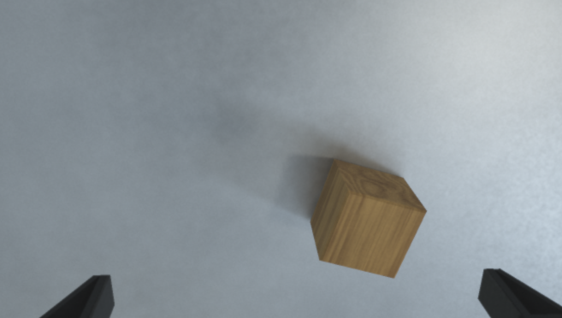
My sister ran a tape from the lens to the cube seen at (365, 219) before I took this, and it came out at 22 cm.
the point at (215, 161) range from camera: 25 cm
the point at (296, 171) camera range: 25 cm
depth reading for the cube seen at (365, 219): 22 cm
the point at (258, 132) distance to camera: 24 cm
